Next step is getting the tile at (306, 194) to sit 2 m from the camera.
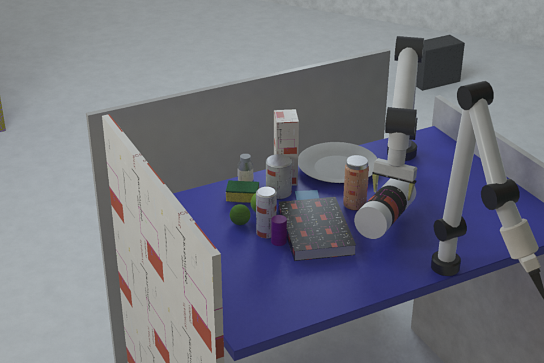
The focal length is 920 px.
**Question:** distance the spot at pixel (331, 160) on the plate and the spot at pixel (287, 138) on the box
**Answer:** 0.25 m

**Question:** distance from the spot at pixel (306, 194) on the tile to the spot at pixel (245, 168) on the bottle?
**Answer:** 0.19 m

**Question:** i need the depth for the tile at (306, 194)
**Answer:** 2.62 m

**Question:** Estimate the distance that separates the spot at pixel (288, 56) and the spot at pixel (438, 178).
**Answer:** 3.03 m

